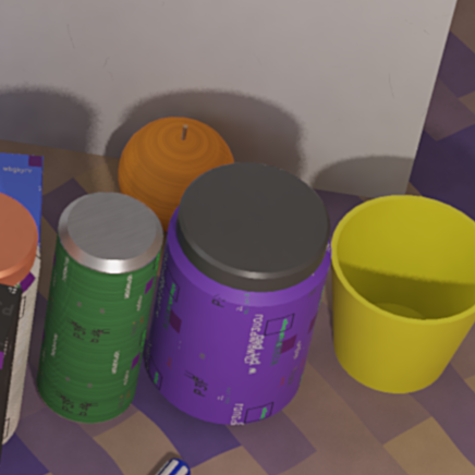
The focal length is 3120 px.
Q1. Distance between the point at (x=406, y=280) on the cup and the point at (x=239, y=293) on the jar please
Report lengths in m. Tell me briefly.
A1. Just about 0.16 meters.

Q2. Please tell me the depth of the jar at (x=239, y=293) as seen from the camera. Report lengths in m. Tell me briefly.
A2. 1.58 meters.

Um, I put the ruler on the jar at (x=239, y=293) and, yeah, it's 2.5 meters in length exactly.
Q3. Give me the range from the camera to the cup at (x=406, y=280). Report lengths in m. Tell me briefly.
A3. About 1.7 meters.

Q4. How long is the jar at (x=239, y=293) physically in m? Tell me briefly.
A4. 2.5 meters can't be right. It looks like about 0.14 meters.

